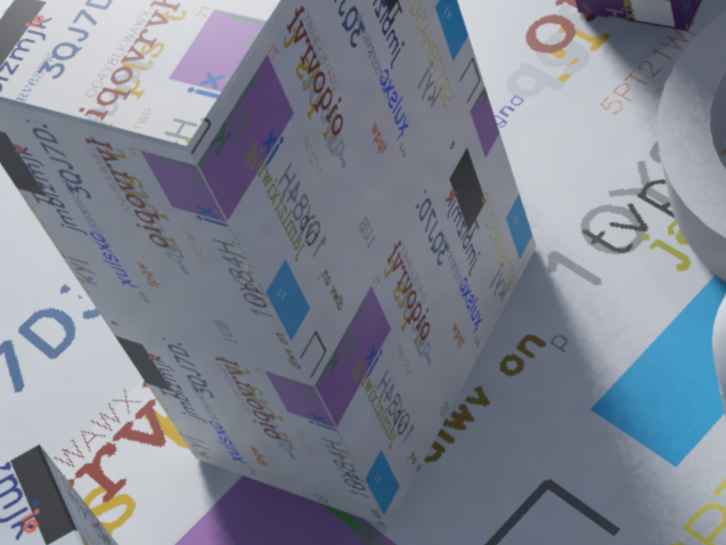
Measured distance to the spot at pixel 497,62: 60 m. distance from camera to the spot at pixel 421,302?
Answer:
50.1 cm
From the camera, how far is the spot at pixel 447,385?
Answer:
52.9 cm
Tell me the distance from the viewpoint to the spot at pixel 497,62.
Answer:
I think there's been a mix-up: it looks like 60.5 cm, not 60 m.
